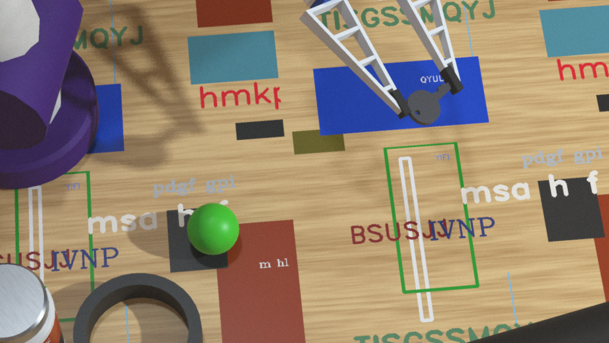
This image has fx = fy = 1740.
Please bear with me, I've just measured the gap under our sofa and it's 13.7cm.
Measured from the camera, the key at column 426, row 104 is 124.9cm away.
